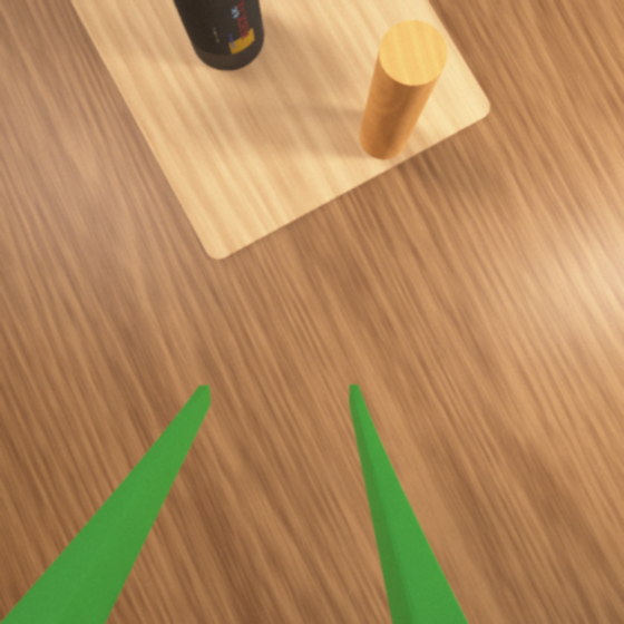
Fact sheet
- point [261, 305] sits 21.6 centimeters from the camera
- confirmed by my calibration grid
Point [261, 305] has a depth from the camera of 21.6 centimeters.
